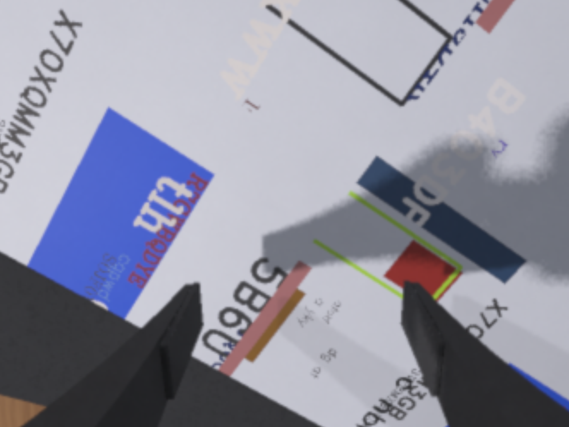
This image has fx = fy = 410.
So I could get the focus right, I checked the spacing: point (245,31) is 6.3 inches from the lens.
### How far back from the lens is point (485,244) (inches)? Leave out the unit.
7.2

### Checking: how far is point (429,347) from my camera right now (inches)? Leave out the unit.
4.9

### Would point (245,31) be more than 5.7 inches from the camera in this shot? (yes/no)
Yes

